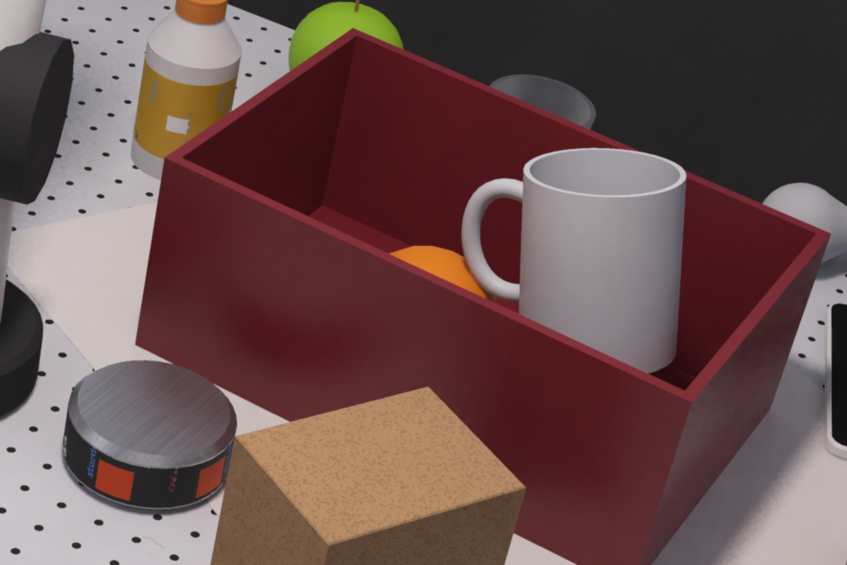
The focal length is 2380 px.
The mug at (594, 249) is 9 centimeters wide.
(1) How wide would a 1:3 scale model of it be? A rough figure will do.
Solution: That would be 3 centimeters.
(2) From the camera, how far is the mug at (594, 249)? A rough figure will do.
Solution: The mug at (594, 249) has a depth from the camera of 90 centimeters.
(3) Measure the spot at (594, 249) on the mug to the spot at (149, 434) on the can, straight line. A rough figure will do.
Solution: The distance from the spot at (594, 249) on the mug to the spot at (149, 434) on the can is 18 centimeters.
